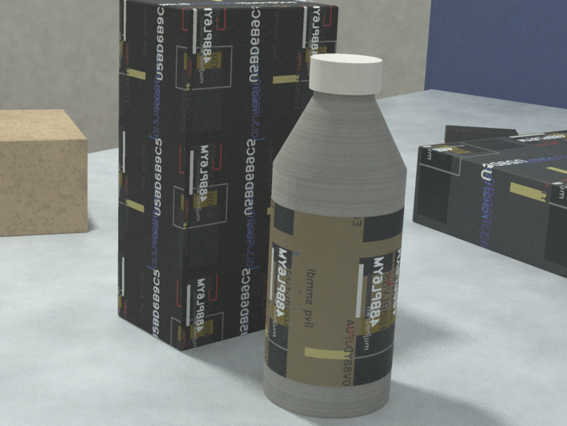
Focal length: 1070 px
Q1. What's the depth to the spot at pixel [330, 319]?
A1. 45 cm

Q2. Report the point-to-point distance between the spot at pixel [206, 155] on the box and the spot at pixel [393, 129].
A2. 63.2 cm

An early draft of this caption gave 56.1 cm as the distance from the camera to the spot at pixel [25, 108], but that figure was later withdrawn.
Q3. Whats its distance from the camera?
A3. 481 cm

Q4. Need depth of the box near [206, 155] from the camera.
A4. 50.7 cm

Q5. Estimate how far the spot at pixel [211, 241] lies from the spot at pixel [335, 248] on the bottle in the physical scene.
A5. 9.7 cm

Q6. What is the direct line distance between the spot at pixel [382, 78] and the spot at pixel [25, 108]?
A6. 162.4 cm

